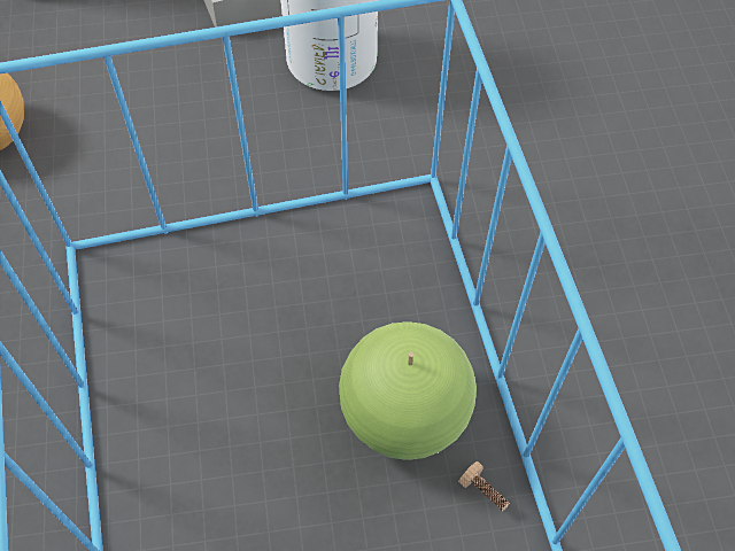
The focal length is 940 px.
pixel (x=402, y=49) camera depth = 640 millimetres.
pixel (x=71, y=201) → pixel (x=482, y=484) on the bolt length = 300 millimetres.
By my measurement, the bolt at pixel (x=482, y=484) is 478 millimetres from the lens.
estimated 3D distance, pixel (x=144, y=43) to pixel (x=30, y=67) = 52 millimetres.
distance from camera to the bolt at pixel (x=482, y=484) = 478 millimetres.
